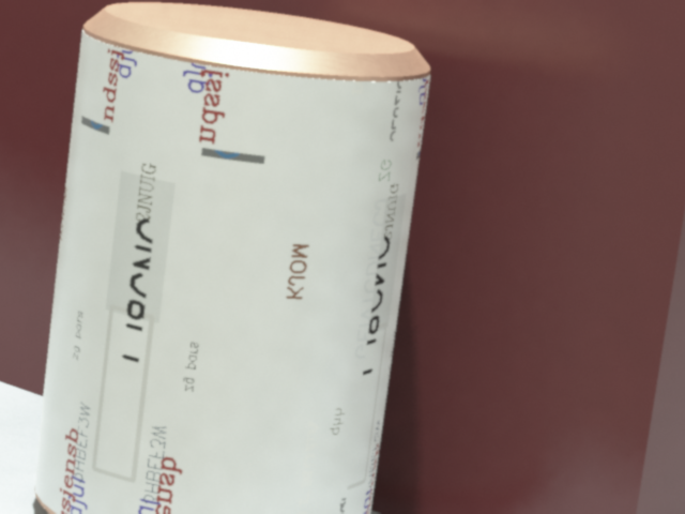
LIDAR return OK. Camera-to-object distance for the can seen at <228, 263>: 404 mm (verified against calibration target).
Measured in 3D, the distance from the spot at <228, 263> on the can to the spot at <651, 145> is 80 mm.
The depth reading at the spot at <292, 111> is 400 mm.
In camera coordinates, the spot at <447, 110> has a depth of 448 mm.
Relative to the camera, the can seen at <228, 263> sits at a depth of 404 mm.
